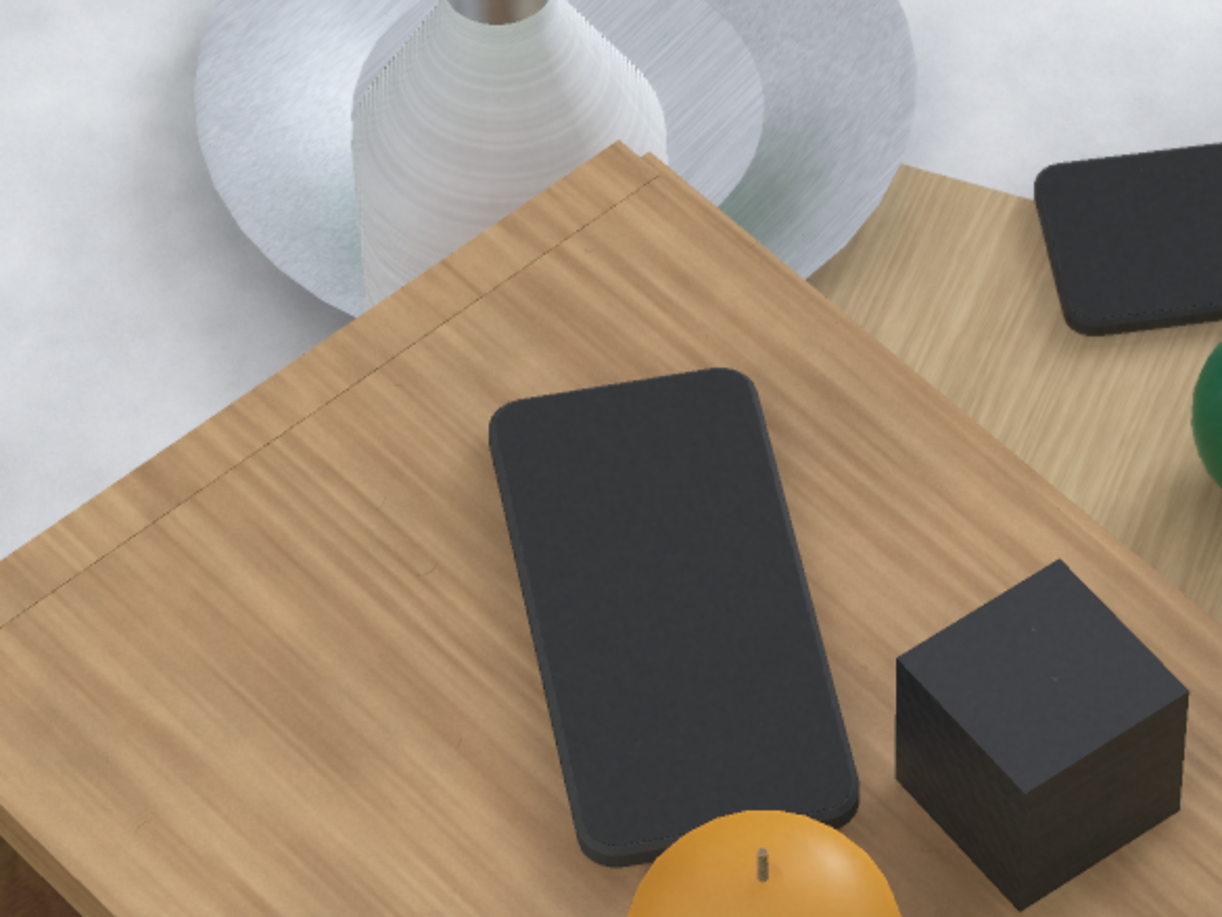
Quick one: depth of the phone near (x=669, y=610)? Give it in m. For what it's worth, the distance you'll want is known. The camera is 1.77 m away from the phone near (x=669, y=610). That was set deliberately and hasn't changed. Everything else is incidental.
1.77 m.
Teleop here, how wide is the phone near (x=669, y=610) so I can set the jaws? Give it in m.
About 0.08 m.
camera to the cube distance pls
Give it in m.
About 1.68 m.
